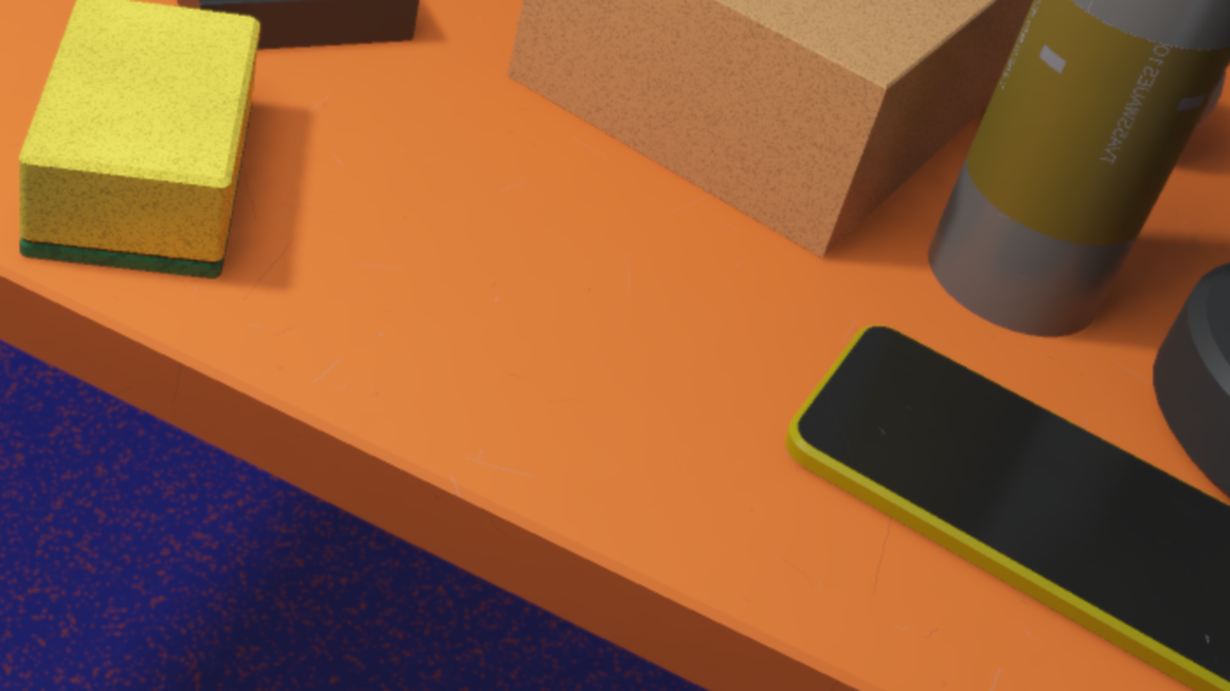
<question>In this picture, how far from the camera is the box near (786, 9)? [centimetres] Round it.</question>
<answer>53</answer>
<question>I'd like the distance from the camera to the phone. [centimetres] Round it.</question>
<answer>45</answer>
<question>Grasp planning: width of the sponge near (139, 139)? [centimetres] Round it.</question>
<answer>6</answer>
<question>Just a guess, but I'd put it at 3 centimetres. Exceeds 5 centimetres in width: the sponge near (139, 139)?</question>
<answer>Yes</answer>
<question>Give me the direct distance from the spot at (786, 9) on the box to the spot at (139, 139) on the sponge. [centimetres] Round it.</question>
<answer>21</answer>
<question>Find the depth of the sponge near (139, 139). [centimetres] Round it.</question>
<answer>47</answer>
